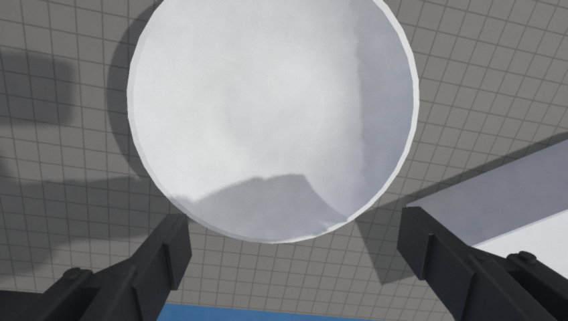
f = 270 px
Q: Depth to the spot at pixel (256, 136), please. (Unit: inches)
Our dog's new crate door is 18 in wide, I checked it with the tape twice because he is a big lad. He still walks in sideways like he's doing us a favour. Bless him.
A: 7.2
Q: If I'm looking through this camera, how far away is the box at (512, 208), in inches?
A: 6.7
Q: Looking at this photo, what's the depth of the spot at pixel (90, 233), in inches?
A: 8
